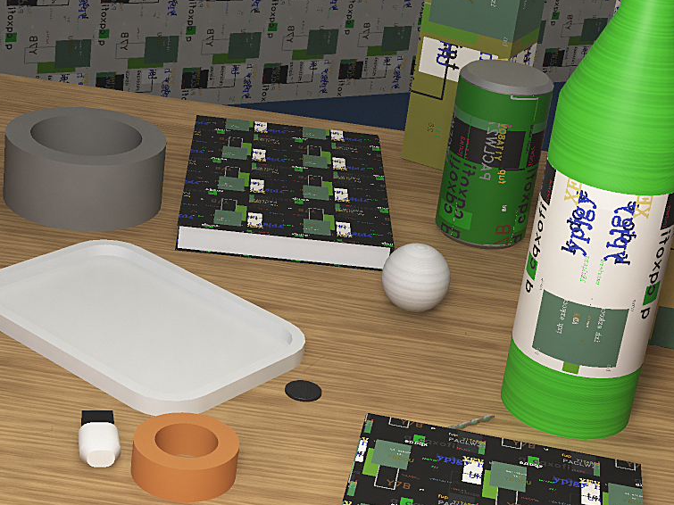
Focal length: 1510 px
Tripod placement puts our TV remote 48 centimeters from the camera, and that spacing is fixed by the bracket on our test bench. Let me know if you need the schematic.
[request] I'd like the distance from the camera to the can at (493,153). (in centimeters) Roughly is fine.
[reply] 103 centimeters
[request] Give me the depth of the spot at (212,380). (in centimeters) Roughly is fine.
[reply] 85 centimeters
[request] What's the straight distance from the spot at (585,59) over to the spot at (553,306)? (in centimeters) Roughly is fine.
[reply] 13 centimeters
